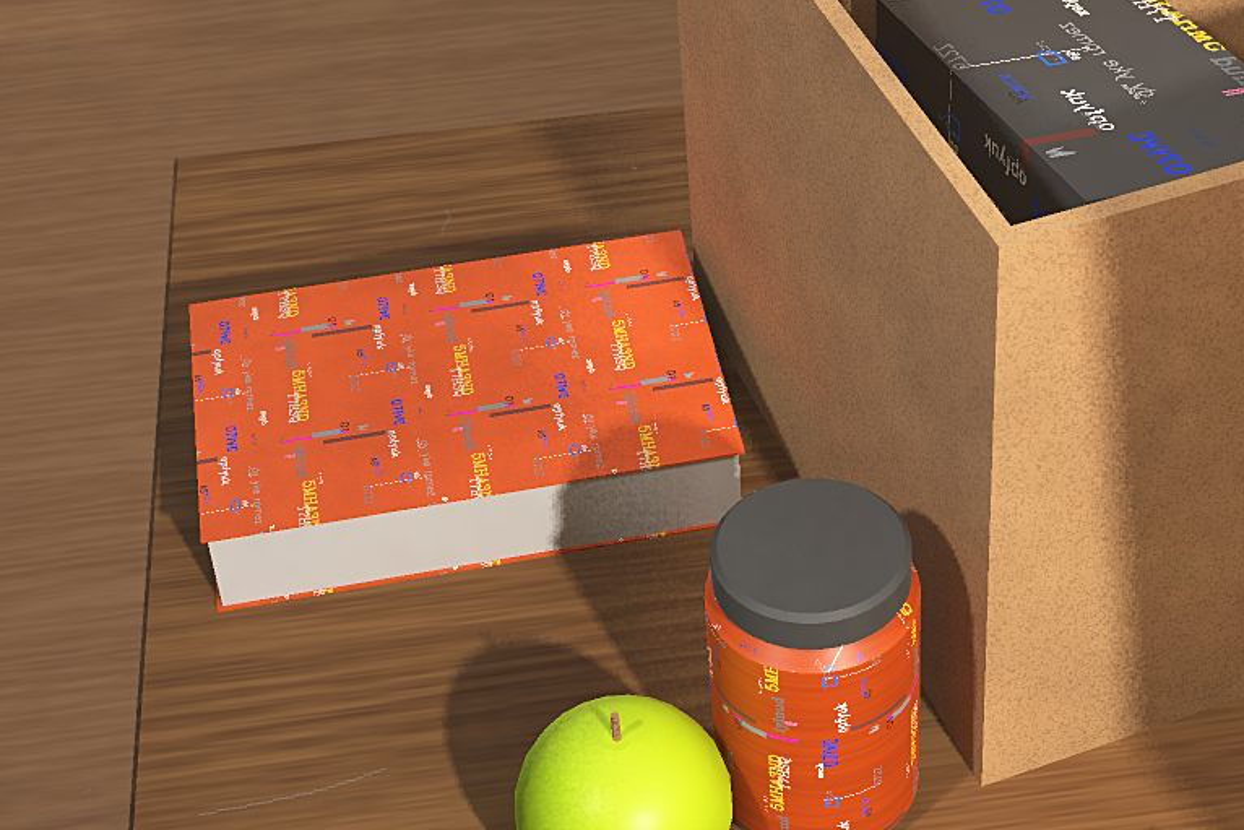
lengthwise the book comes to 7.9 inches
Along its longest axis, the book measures 7.9 inches.
